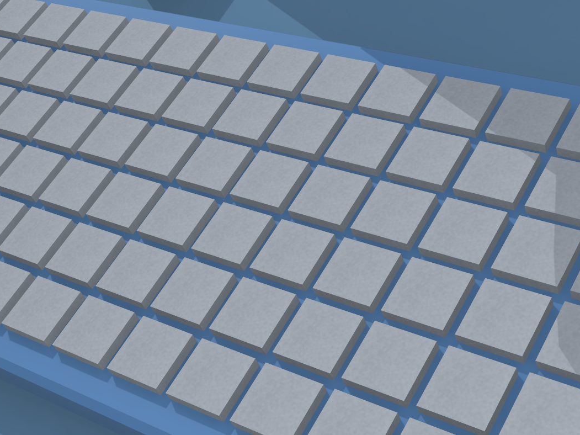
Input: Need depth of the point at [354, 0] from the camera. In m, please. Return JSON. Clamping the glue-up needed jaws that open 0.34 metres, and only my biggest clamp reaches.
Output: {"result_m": 0.35}
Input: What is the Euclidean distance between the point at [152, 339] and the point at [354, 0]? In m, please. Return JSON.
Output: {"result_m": 0.15}
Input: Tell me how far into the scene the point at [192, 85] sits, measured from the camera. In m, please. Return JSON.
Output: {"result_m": 0.32}
